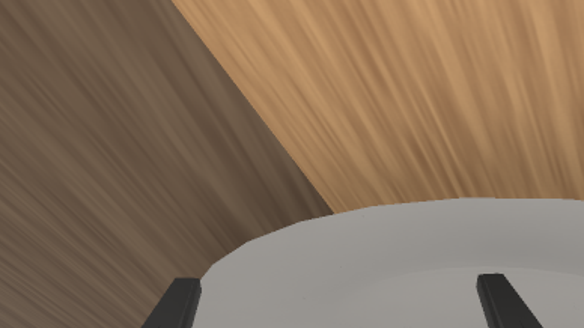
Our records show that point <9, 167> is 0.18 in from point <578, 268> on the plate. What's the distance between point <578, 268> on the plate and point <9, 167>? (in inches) That 0.18 in doesn't fit this picture. I'd estimate 6 in.
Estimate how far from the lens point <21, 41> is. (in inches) 4.6 in
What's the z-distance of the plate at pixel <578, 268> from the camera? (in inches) 4.8 in
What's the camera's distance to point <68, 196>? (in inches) 6.5 in
